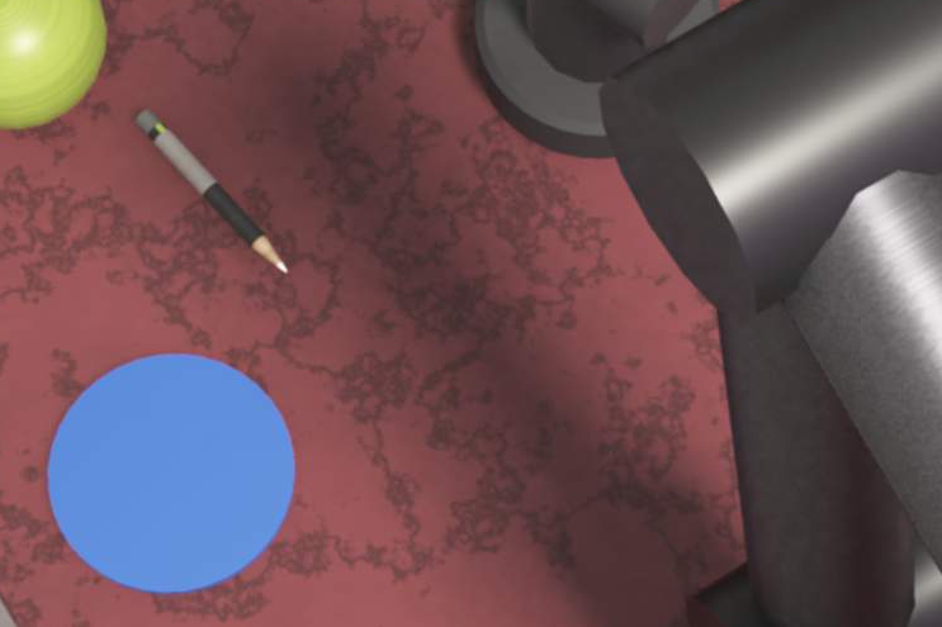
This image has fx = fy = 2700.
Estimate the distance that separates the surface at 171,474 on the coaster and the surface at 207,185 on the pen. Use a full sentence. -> Going straight from the surface at 171,474 on the coaster to the surface at 207,185 on the pen covers 12.9cm.
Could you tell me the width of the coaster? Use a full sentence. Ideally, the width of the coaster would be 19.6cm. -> The width of the coaster is 10.2cm.
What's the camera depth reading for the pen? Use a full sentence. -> The z-distance from the camera to the pen is 117.3cm.
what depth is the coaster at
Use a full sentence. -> Along the camera's viewing axis, the coaster is 113.5cm out.
